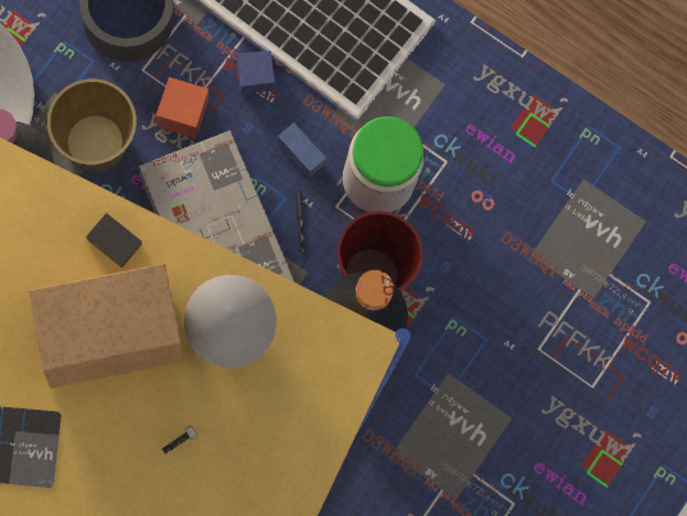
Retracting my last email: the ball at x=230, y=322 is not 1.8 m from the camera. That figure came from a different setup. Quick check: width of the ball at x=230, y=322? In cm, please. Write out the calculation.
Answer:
Depth ≈ 145.4 cm
Edges: (184, 321), (275, 321)
Size in pixels = 275 − 184 = 91 px
Focal length ≈ 2070 px
True size = depth × size in pixels ÷ focal length = 145.4 × 91 ÷ 2070 = 6.4 cm
